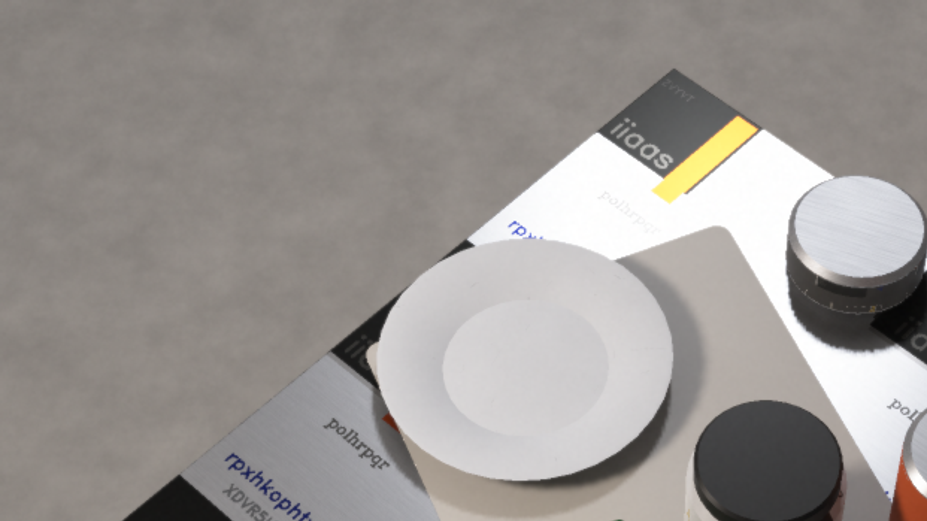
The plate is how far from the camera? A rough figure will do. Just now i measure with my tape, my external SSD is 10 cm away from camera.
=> 132 cm
